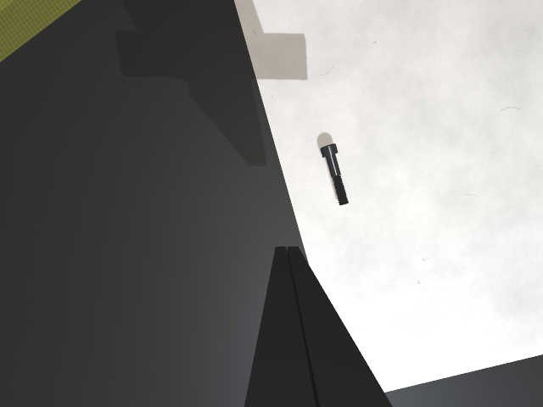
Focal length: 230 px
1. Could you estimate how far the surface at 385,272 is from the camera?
19.6 centimeters
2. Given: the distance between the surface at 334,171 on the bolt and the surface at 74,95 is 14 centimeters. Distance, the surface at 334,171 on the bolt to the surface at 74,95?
14 centimeters
